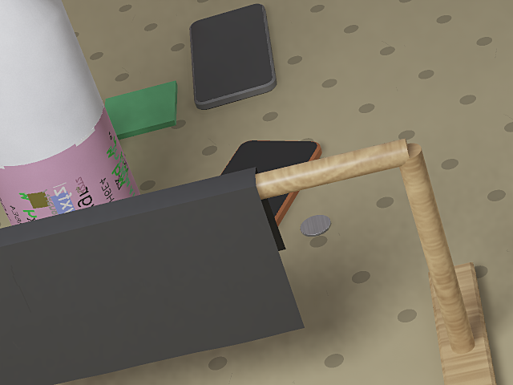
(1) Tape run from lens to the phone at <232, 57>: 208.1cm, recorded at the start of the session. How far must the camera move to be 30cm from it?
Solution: 178.1cm
